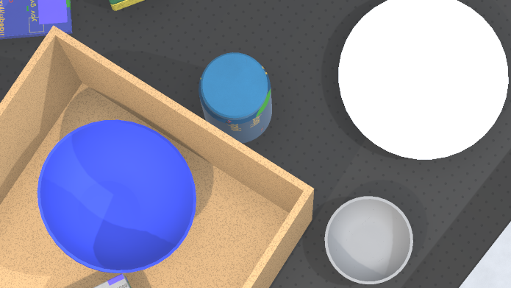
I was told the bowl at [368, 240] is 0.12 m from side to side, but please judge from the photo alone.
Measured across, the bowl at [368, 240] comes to 0.09 m.
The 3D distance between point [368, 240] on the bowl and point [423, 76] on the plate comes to 0.19 m.
